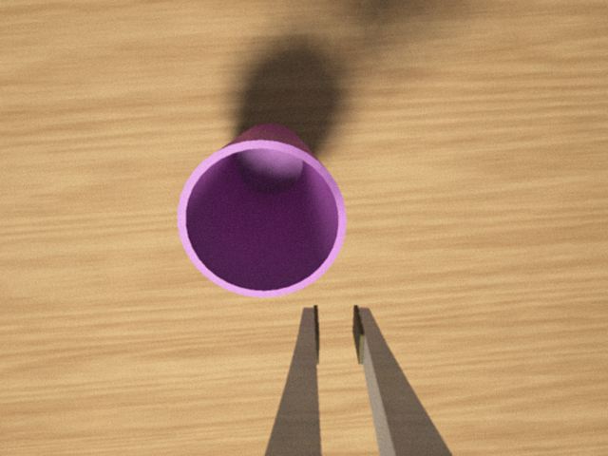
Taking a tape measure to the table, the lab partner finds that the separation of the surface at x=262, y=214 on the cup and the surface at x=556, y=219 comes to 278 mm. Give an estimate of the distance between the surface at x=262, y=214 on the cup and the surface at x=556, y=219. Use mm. 278 mm.
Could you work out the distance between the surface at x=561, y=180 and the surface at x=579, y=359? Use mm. 212 mm.
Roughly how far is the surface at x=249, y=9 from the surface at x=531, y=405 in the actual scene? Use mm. 502 mm.
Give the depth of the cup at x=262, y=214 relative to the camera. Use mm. 347 mm.
